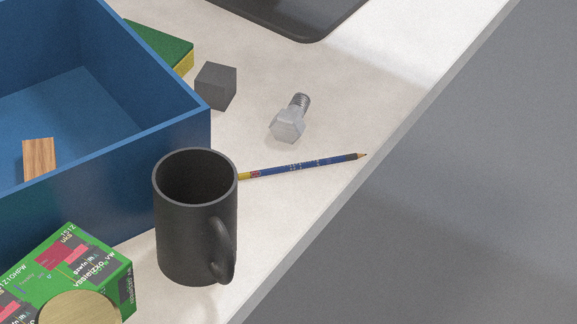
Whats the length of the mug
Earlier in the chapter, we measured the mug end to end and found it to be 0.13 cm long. 0.13 cm can't be right. It looks like about 0.127 m.
